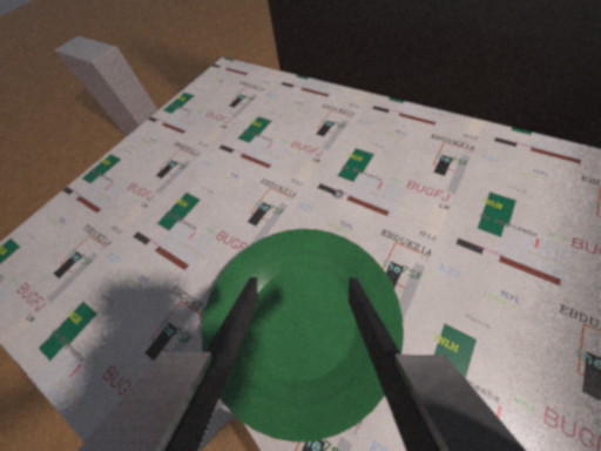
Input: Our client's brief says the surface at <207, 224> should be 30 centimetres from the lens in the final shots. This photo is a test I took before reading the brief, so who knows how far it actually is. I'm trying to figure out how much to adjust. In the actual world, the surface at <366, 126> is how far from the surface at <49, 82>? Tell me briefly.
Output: ~268 centimetres
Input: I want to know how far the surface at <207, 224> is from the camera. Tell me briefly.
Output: Approximately 31.7 centimetres.
